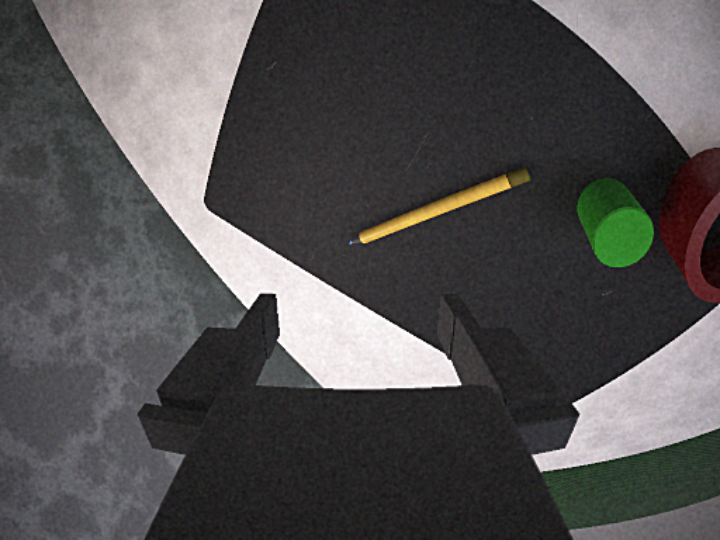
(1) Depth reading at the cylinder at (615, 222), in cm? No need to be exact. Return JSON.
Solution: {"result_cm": 17}
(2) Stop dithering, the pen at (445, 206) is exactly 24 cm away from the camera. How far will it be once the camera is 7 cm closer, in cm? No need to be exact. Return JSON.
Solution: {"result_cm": 17}
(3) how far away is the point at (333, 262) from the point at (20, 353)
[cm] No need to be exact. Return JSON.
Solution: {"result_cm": 39}
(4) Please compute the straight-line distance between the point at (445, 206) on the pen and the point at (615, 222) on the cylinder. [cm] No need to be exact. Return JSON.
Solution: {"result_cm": 12}
